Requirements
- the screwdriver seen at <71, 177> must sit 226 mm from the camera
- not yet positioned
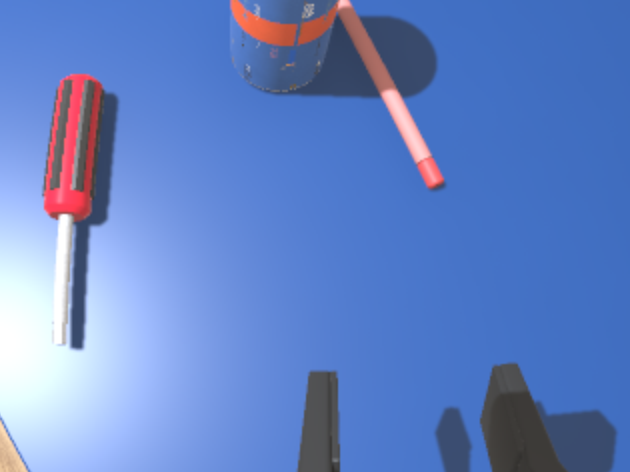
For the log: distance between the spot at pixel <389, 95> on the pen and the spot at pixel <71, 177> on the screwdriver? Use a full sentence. A straight line from the spot at pixel <389, 95> on the pen to the spot at pixel <71, 177> on the screwdriver would be 172 mm long.
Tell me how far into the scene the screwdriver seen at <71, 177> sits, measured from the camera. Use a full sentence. In camera coordinates, the screwdriver seen at <71, 177> has a depth of 278 mm.
